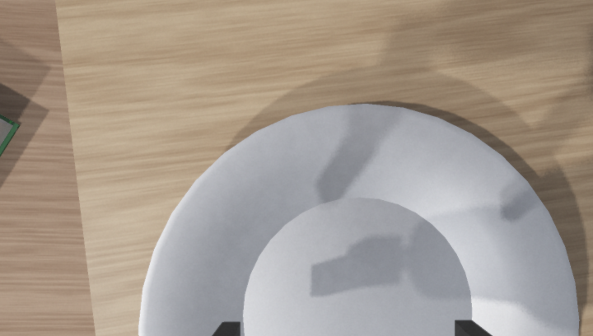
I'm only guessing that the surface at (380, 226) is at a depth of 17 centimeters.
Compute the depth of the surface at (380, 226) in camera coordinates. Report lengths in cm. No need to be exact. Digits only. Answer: 19
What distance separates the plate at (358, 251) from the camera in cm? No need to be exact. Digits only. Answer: 19
